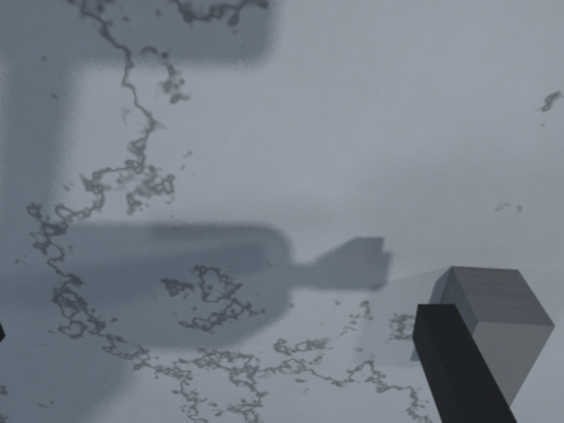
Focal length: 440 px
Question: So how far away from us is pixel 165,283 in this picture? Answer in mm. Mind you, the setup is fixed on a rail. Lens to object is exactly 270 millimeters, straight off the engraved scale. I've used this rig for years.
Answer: 270

